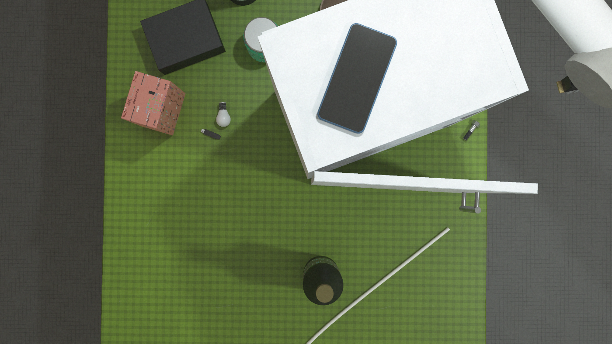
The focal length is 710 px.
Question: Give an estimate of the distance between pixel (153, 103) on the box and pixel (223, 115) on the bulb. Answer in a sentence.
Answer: The 3D distance between pixel (153, 103) on the box and pixel (223, 115) on the bulb comes to 18.4 cm.

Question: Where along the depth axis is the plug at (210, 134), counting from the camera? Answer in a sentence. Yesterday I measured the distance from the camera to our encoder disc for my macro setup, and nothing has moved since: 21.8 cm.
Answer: The camera is separated from the plug at (210, 134) by 152.5 cm.

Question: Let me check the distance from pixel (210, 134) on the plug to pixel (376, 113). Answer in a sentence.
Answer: From pixel (210, 134) on the plug to pixel (376, 113) it is 62 cm.

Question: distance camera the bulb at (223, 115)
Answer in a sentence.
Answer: Along the camera's viewing axis, the bulb at (223, 115) is 150.3 cm out.

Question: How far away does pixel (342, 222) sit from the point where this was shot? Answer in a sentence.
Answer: The depth of pixel (342, 222) is 152.7 cm.

